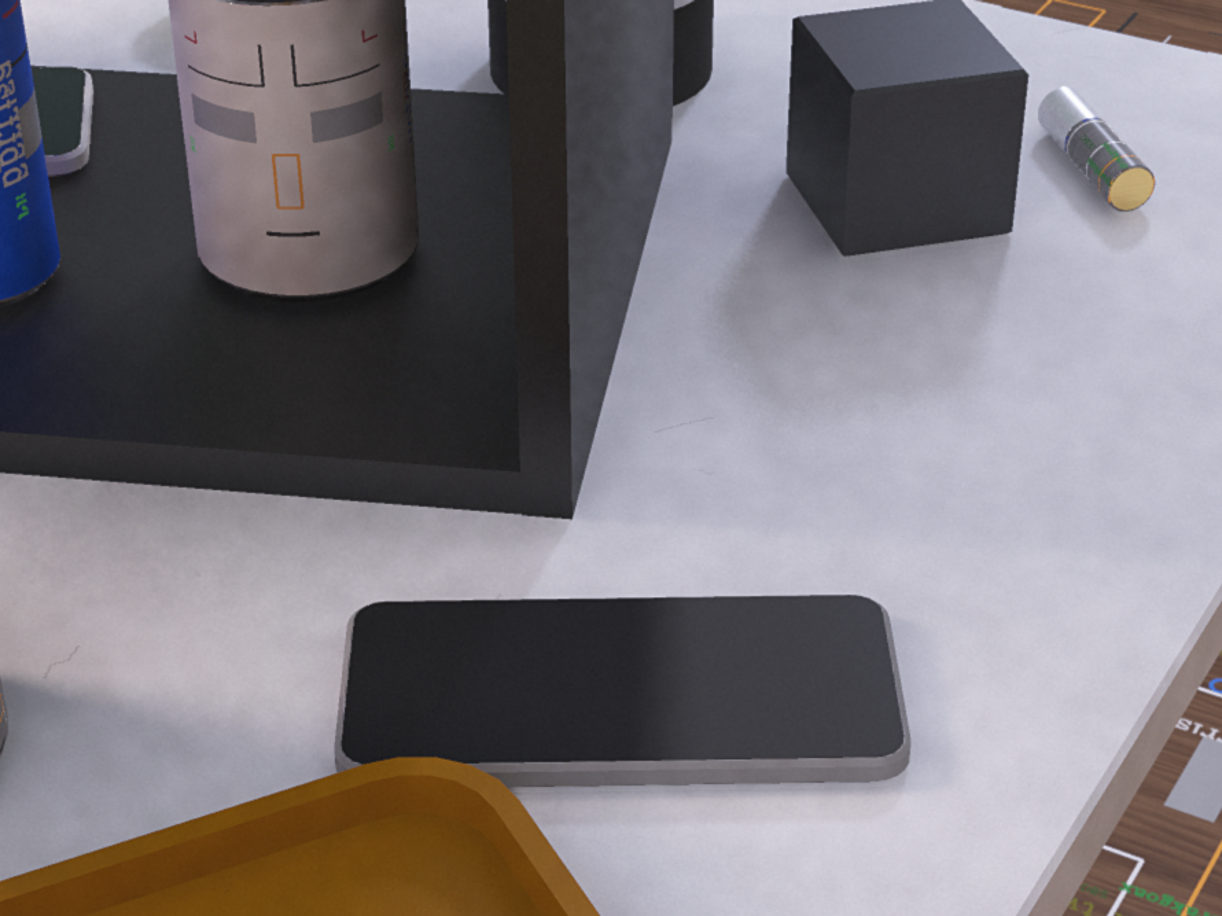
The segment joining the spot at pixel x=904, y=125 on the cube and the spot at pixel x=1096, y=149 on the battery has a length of 0.09 meters.
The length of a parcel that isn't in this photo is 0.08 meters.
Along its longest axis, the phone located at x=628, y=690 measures 0.15 meters.
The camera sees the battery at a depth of 0.9 meters.
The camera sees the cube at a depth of 0.84 meters.
